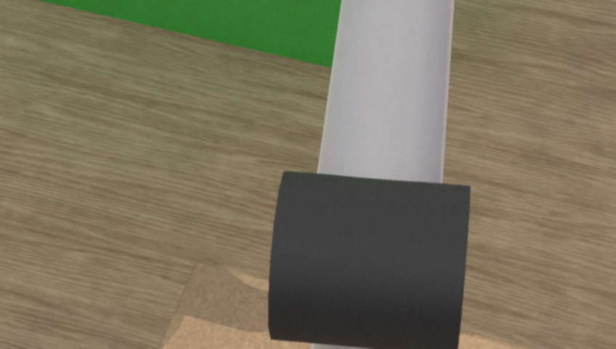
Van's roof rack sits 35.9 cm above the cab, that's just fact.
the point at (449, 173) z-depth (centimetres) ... 224.9
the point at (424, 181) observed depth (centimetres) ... 83
